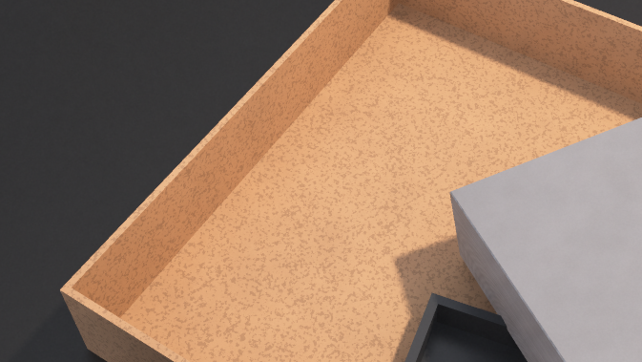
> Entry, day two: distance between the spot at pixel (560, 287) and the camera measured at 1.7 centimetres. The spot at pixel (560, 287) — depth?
I think there's been a mix-up: it looks like 56 centimetres, not 1.7 centimetres.
